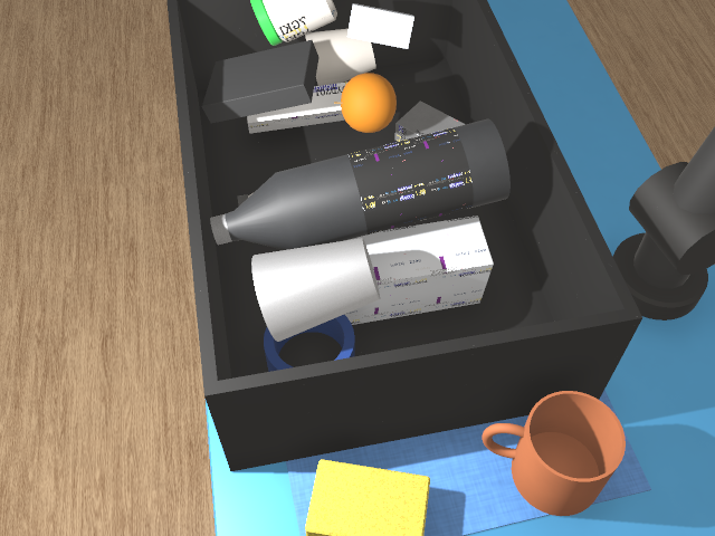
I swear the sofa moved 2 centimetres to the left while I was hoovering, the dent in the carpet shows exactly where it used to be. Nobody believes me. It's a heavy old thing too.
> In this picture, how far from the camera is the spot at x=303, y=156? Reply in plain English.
The scene depth at the spot at x=303, y=156 is 107.5 centimetres.
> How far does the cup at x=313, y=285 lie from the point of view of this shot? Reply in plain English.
In camera coordinates, the cup at x=313, y=285 has a depth of 76.3 centimetres.
